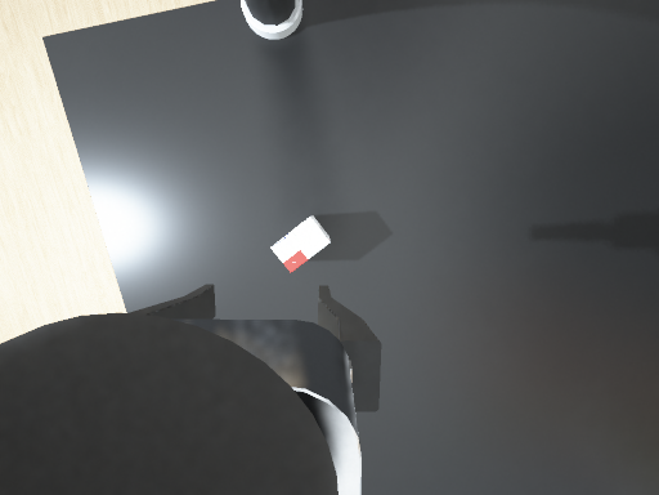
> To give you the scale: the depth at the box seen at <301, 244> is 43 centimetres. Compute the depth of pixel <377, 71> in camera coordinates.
The depth is 50 centimetres.
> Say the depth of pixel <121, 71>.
It's 49.1 centimetres away.
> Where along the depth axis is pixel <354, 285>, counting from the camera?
Depth: 54.6 centimetres.
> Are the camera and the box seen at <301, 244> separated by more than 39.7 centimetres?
yes
